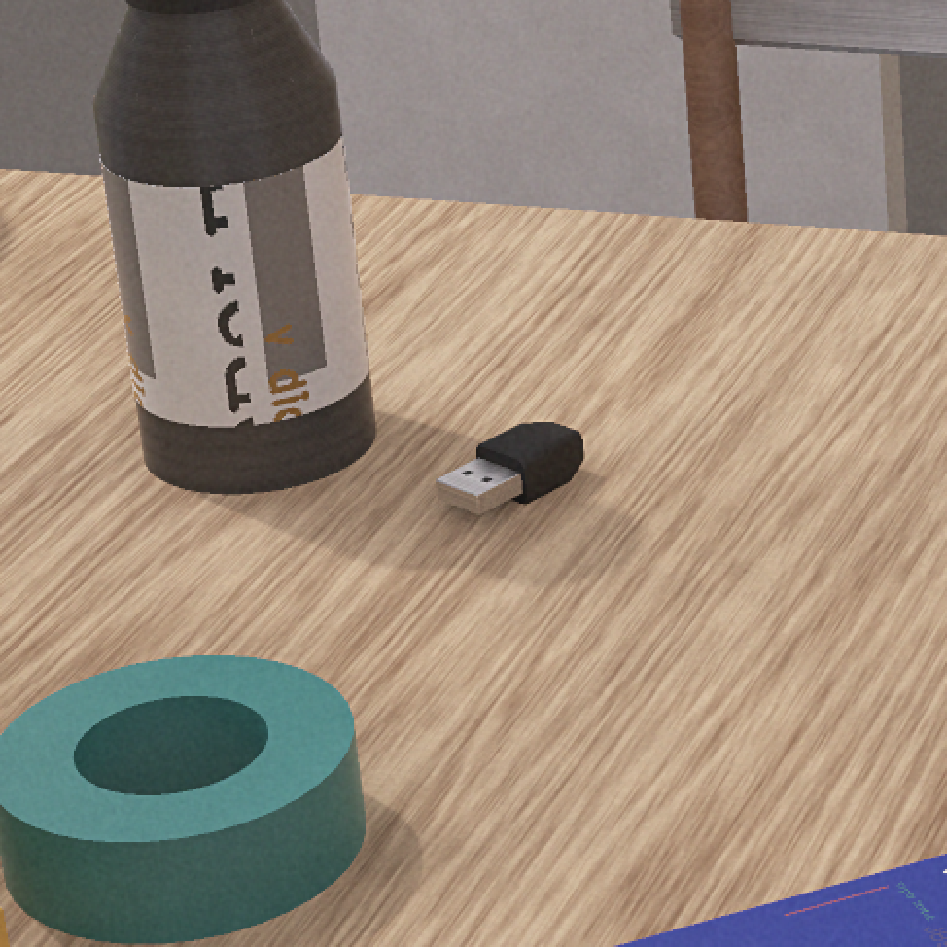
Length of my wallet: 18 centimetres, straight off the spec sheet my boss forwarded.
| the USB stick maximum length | 3 centimetres. |
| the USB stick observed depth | 72 centimetres. |
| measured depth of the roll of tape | 58 centimetres. |
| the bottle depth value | 71 centimetres. |
